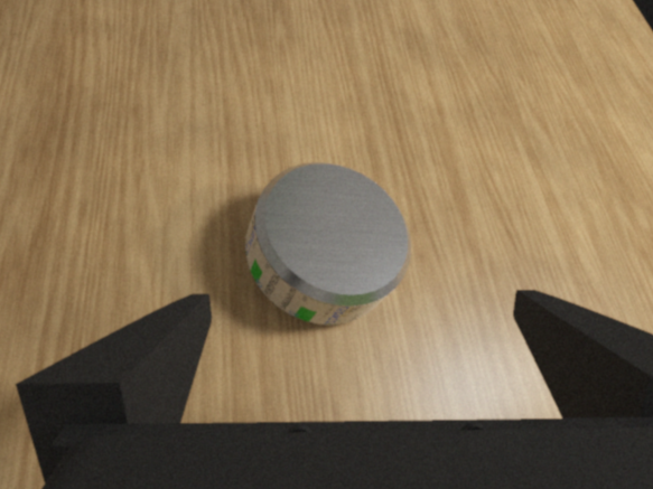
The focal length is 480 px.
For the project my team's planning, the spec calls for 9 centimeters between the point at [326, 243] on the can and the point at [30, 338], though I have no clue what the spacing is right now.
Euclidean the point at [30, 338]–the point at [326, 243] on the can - 14 centimeters
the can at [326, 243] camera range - 24 centimeters
